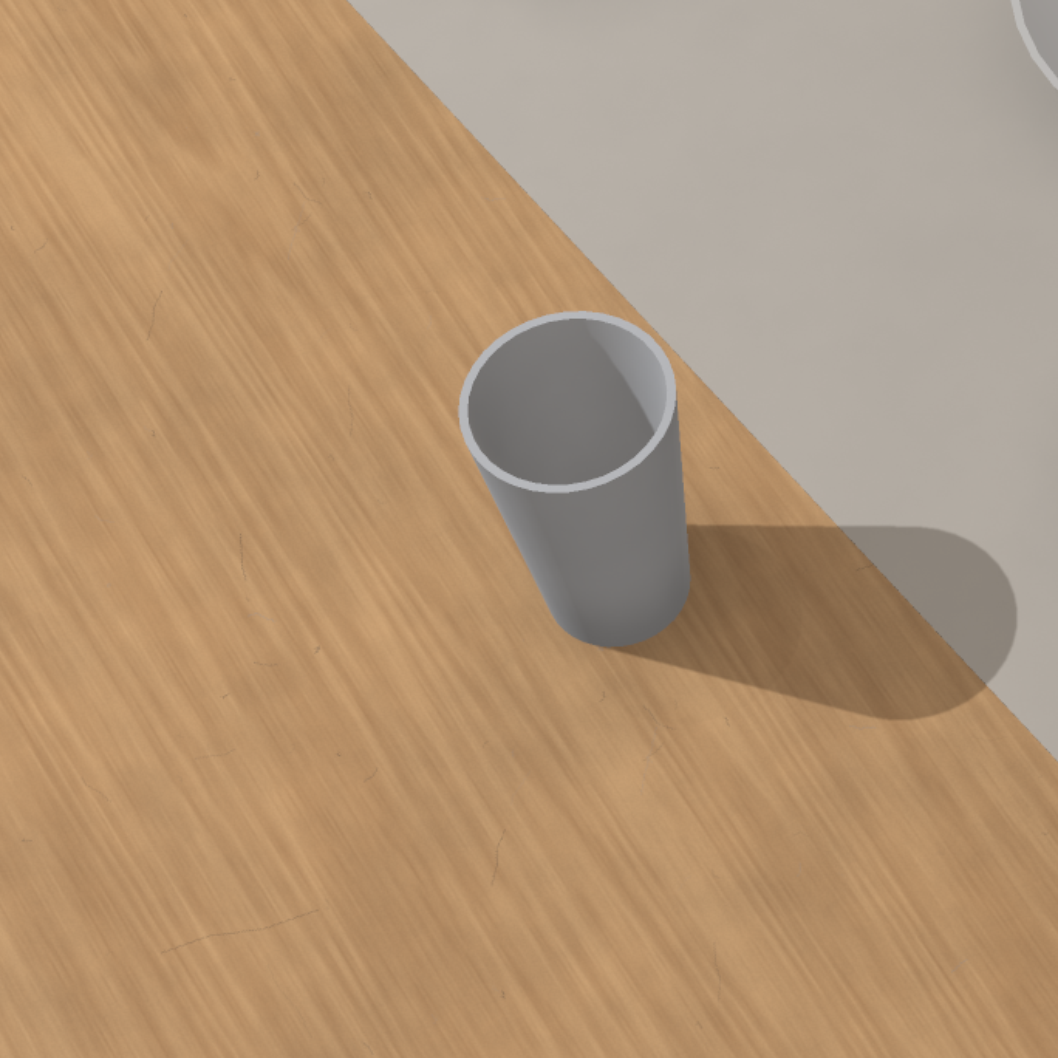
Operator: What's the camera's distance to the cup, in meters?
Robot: 1.69 metres
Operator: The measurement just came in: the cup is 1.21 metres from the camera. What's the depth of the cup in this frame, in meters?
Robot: 1.21 metres
